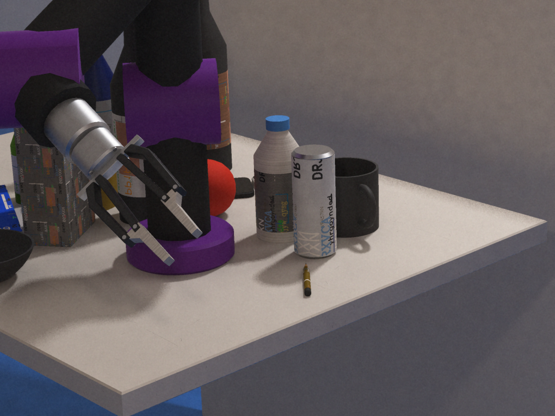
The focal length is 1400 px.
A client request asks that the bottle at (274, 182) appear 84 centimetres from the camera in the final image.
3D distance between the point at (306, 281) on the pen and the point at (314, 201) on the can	11 centimetres
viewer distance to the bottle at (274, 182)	176 centimetres
